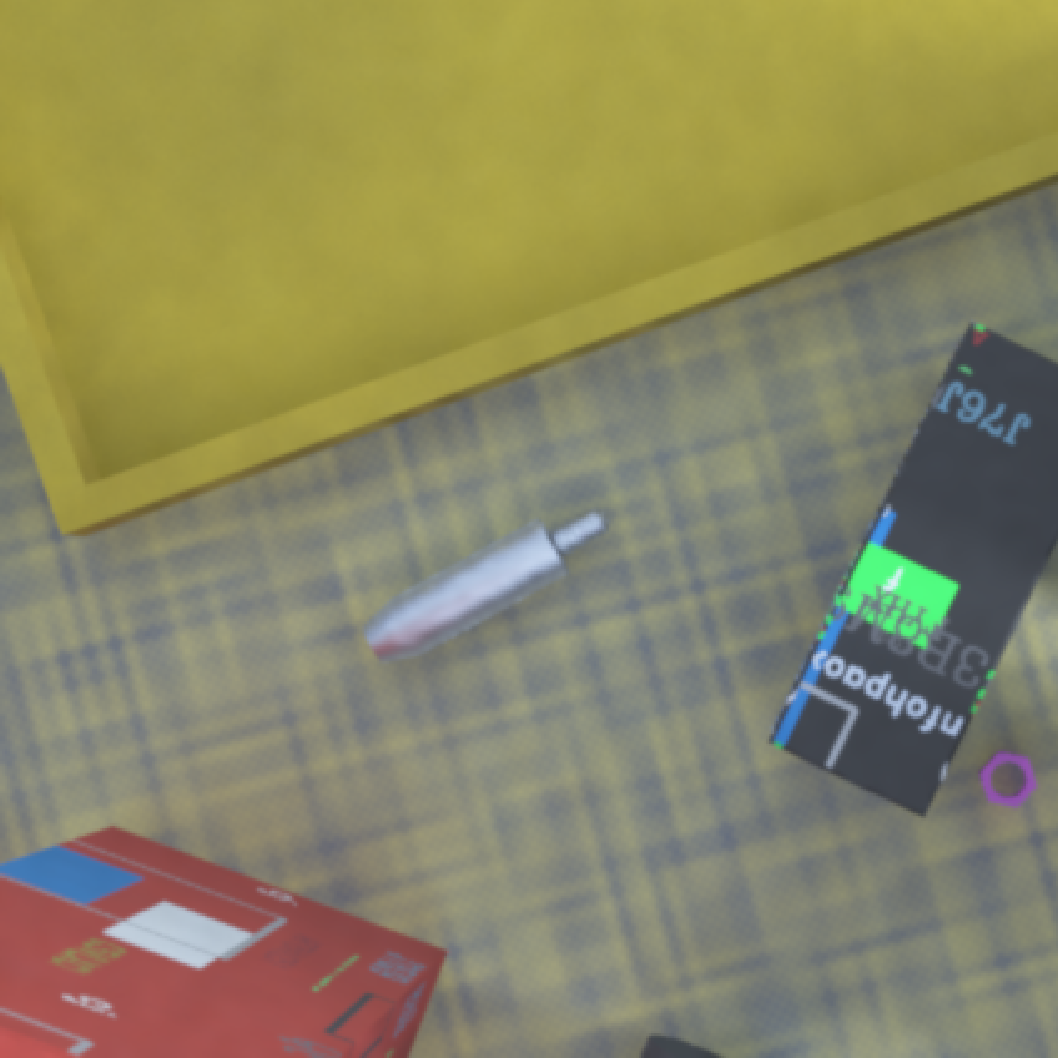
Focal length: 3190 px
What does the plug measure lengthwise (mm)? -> 50 millimeters.
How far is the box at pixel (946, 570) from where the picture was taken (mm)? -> 534 millimeters.
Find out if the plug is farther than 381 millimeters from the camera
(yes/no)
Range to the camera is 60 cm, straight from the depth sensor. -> Yes.
